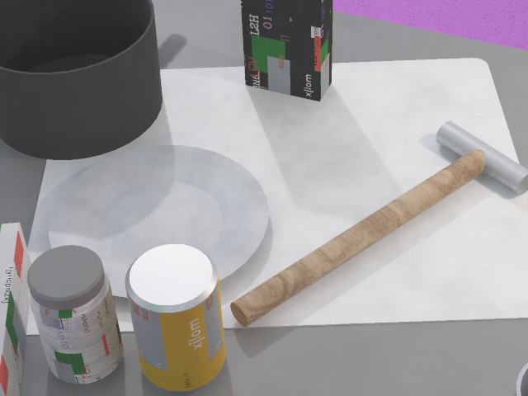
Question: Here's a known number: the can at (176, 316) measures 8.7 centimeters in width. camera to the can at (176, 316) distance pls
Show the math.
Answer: True size = 8.7 cm (your figure)
Endpoints: (133, 324), (221, 311)
Size in the image = √((221 - 133)² + (324 - 311)²) = 89 px
Focal length ≈ 980 px
Distance from the camera = focal length × true size / size in the image = 980 × 8.7 / 89 = 95.8 cm
